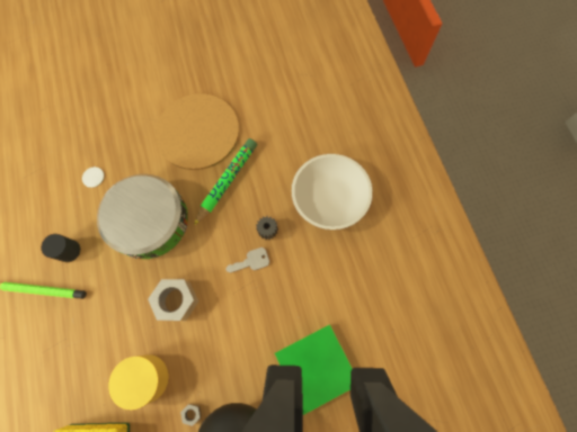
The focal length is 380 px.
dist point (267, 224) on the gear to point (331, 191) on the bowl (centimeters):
7.8
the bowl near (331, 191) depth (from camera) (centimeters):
41.2
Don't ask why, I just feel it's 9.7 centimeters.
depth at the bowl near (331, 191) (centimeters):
41.2
